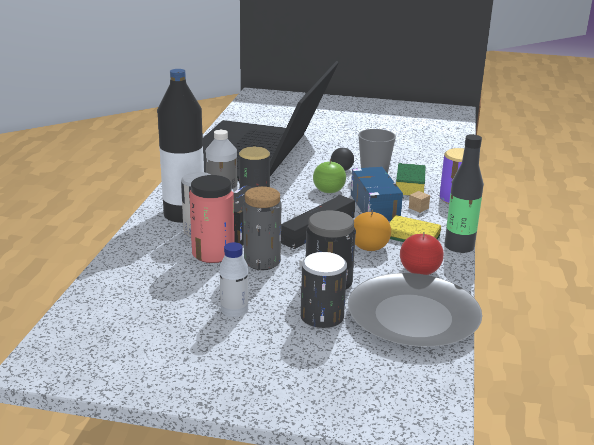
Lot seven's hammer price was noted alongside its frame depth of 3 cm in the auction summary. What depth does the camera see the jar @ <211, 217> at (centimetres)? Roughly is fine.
It's roughly 145 cm from the lens.
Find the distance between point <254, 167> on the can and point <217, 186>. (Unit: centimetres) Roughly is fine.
The distance is about 23 cm.
